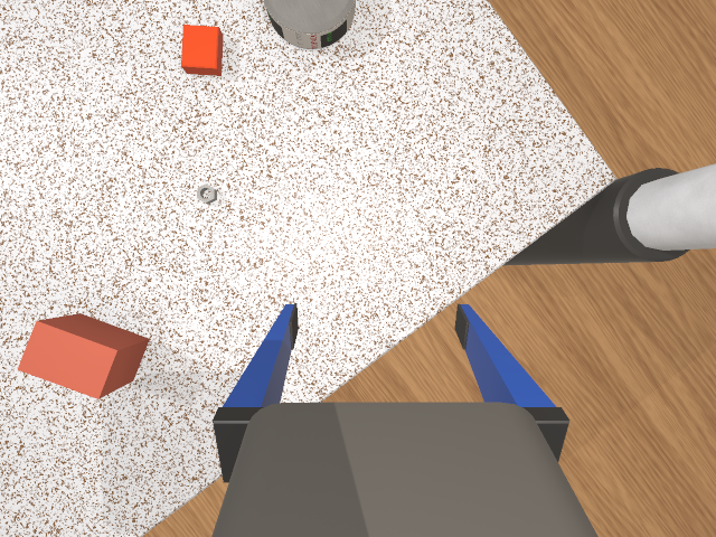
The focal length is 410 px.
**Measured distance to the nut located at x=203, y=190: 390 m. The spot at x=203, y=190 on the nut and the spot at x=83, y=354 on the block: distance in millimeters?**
173 mm.

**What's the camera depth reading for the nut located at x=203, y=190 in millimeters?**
I think there's been a mix-up: it looks like 392 mm, not 390 m.

